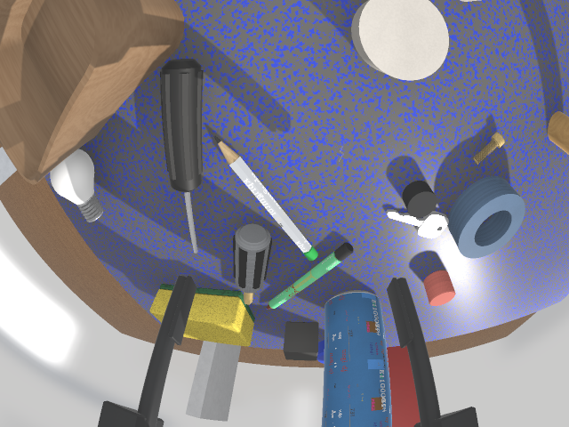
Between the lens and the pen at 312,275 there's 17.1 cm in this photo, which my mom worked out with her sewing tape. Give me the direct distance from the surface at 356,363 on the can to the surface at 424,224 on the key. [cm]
I get 10.7 cm.
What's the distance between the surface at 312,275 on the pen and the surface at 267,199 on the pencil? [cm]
I get 7.4 cm.
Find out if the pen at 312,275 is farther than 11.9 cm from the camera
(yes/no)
Yes
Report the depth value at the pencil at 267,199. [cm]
The camera is 12.9 cm from the pencil at 267,199.
